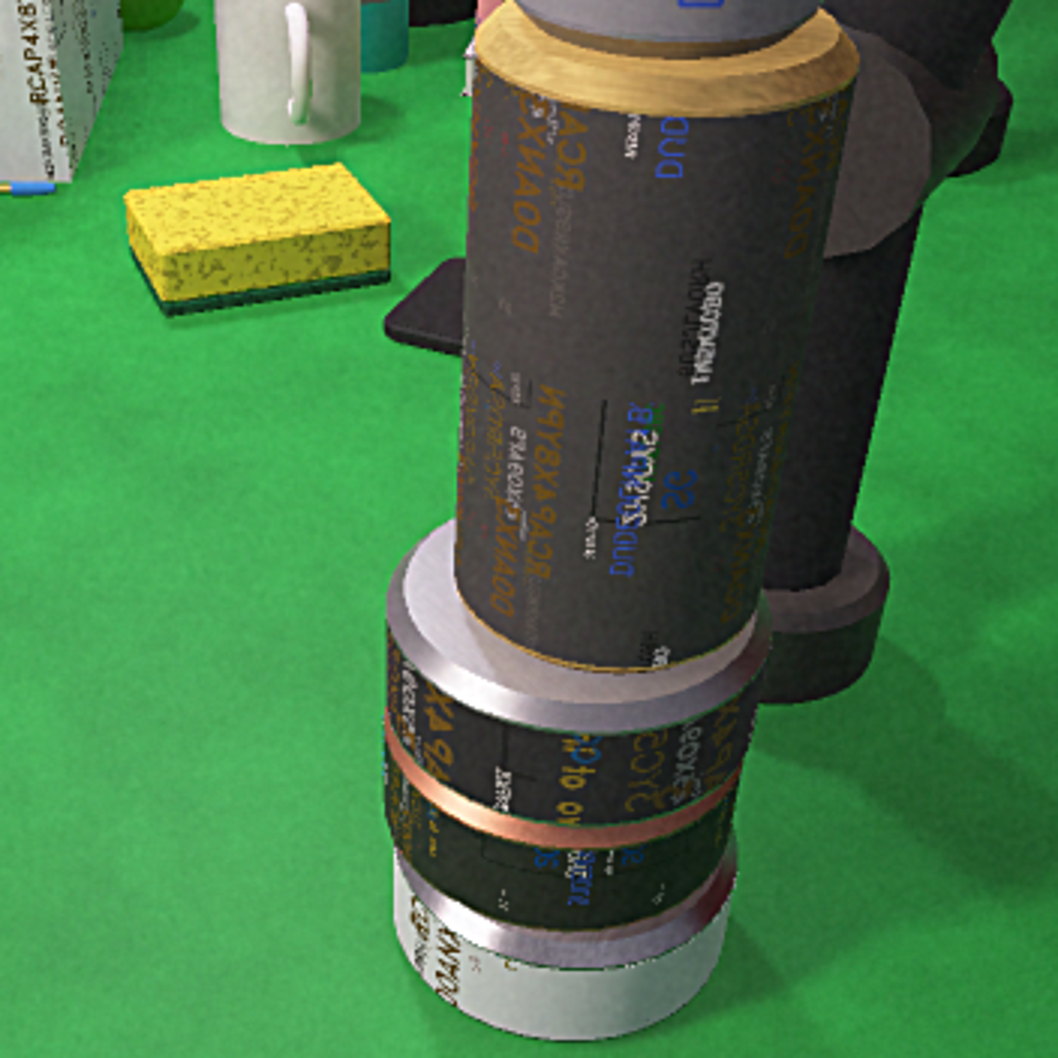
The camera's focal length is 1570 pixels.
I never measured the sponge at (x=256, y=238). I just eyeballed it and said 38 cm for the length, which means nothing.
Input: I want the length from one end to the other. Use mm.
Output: 113
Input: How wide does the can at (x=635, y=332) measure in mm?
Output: 62
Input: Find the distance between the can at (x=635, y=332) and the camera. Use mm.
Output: 270
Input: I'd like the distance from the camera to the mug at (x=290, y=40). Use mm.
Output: 773
